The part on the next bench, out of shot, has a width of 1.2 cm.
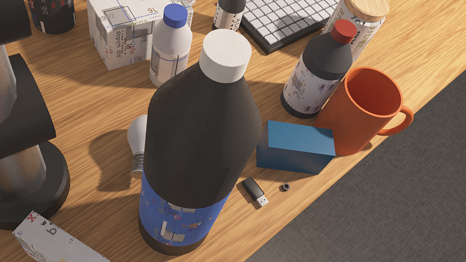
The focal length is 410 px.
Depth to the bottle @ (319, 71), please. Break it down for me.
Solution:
Physical size ≈ 6.4 cm
Edges: (301, 54), (340, 82)
Apparent size = √((340 - 301)² + (82 - 54)²) = 48 px
Depth = focal length · physical size / apparent size = 410 · 6.4 / 48 = 54.7 cm
